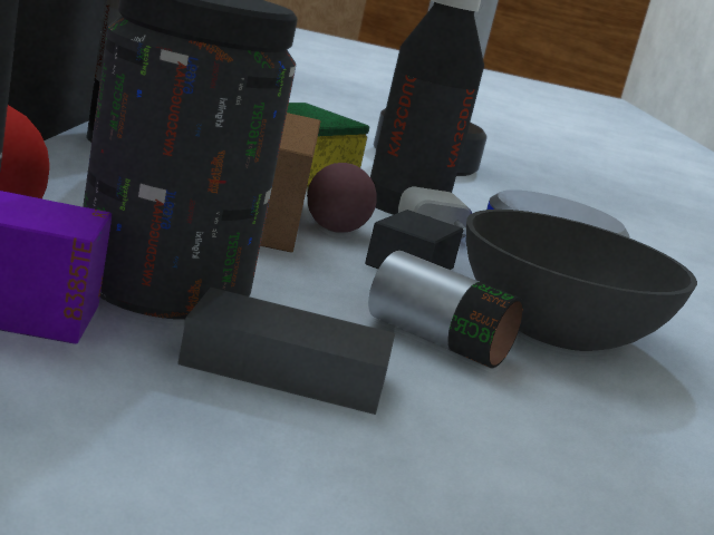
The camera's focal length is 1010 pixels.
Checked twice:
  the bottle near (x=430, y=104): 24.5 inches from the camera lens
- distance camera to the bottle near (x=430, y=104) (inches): 24.5
